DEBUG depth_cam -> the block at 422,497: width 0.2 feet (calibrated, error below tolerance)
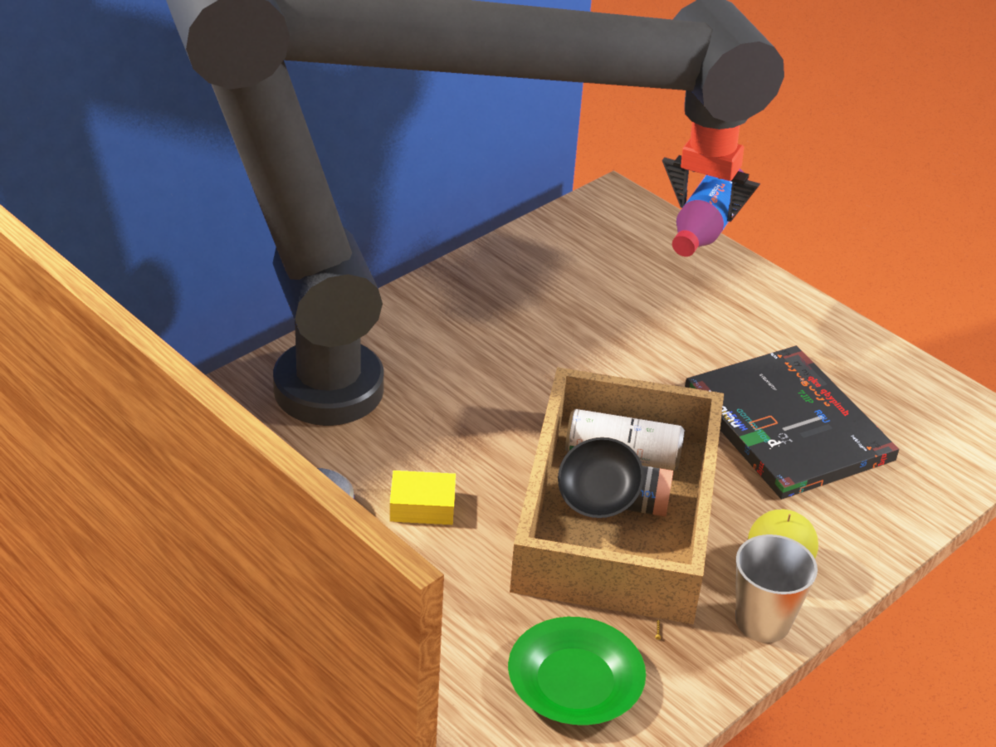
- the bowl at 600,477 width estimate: 0.3 feet
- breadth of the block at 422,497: 0.2 feet
